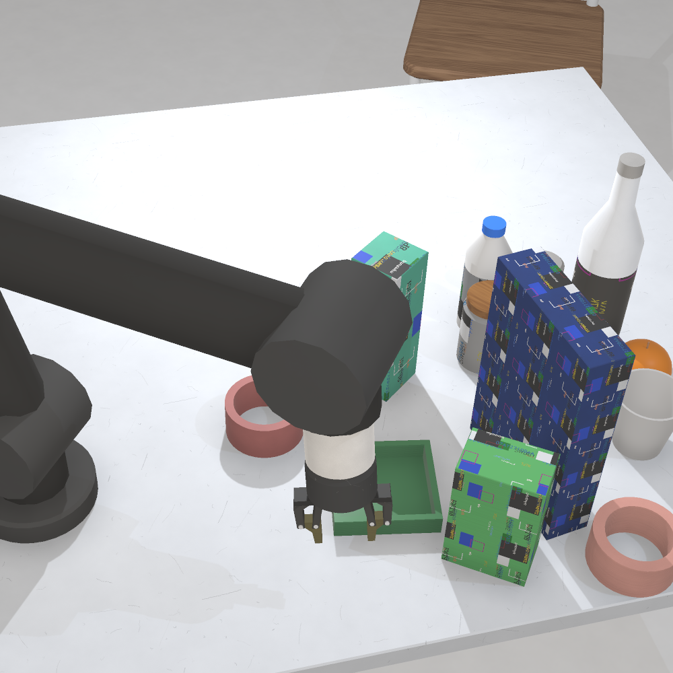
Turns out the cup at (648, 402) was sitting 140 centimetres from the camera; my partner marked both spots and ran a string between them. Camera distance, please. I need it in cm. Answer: 140 centimetres.
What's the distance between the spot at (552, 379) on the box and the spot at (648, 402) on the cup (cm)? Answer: 26.8 centimetres.
